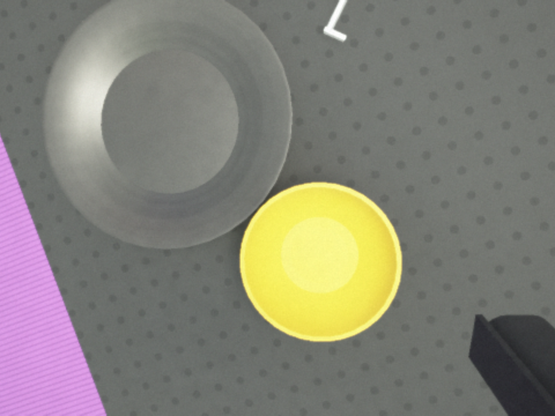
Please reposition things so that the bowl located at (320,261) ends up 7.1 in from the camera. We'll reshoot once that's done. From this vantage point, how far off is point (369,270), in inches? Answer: about 15 in
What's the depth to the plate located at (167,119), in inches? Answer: about 15.7 in
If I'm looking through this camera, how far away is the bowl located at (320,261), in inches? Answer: about 15.5 in
